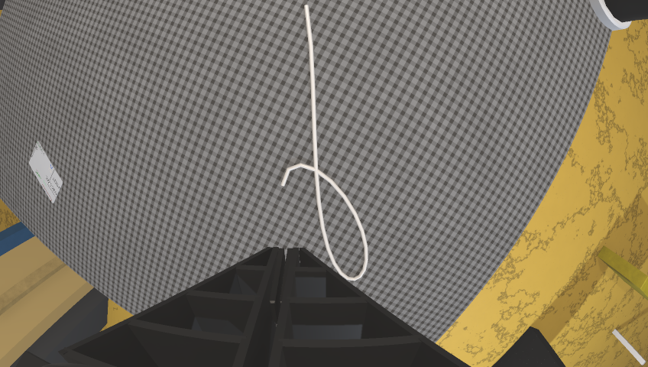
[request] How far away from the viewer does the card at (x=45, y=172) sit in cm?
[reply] 30.9 centimetres.
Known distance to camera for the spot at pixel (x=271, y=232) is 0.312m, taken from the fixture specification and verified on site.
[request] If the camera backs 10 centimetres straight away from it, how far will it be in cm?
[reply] 41.2 centimetres.
